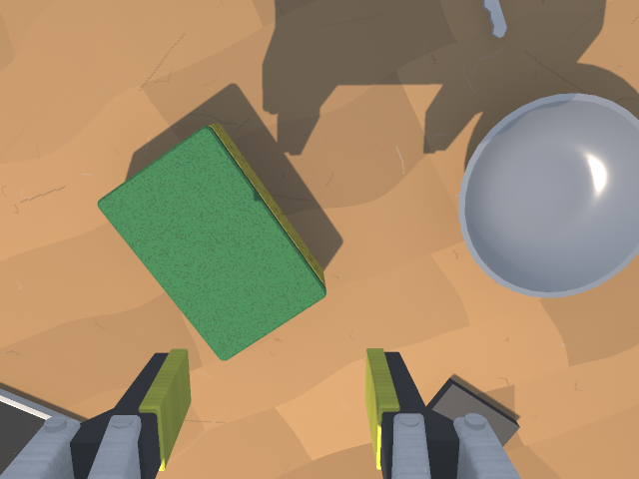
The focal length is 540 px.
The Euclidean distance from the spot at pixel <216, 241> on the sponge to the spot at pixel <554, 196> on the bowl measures 7 inches.
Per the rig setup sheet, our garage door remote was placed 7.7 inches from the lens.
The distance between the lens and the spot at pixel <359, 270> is 11 inches.
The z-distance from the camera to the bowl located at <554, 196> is 11 inches.
